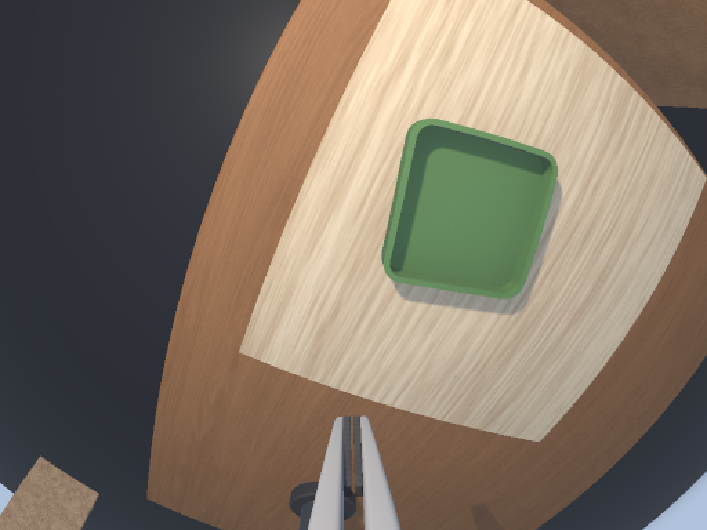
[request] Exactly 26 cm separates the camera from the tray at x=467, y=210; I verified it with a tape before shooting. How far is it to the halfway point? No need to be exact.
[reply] Going by the figure you gave, it's 13 cm.
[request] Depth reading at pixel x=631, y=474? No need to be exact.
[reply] The depth is 155 cm.
